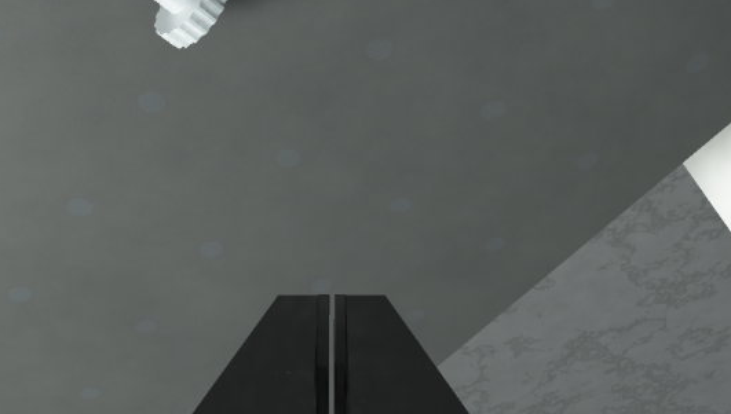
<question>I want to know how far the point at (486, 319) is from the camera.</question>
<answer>15.7 inches, roughly.</answer>
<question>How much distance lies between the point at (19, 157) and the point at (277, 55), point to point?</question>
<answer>Close to 3.7 inches.</answer>
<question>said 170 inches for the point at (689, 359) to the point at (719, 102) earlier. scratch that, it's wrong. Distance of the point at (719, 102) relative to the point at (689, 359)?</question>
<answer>I get 86.4 inches.</answer>
